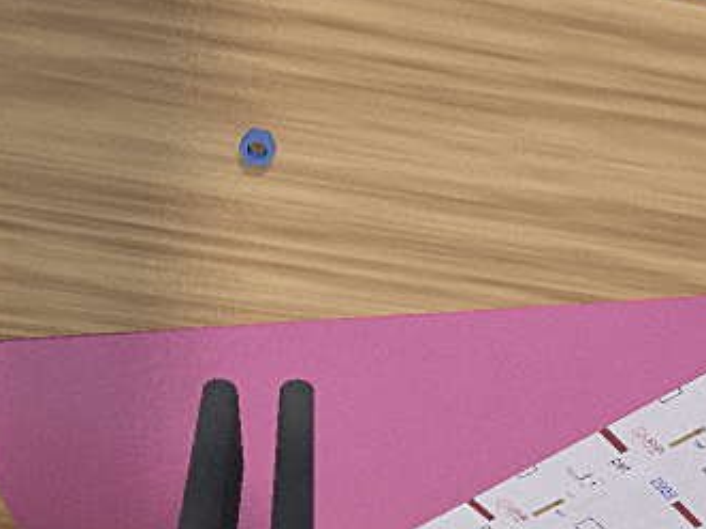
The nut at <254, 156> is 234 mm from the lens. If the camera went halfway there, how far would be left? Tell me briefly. Going by the figure you gave, it's 117 mm.
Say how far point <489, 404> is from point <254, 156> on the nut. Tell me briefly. It comes to 135 mm.
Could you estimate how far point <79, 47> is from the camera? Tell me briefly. Depth: 217 mm.
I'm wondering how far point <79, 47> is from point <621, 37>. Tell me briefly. Straight line: 152 mm.
